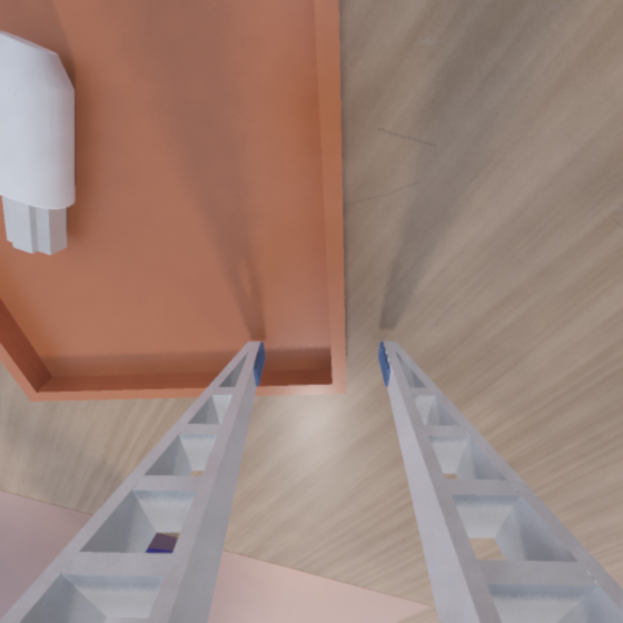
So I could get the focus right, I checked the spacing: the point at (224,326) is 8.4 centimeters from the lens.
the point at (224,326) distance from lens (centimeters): 8.4
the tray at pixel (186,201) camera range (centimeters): 6.7
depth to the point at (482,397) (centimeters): 9.7
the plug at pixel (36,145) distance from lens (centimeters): 5.4
